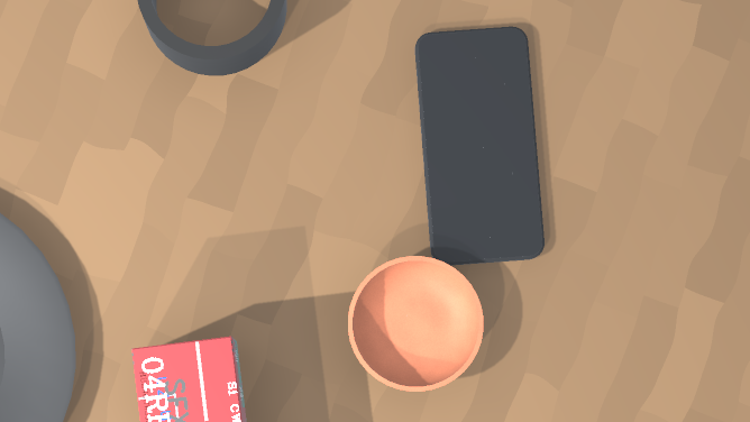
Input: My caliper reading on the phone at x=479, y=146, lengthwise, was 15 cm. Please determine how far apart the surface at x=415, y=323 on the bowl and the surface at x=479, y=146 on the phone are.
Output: 12 cm.
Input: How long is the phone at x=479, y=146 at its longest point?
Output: 15 cm.
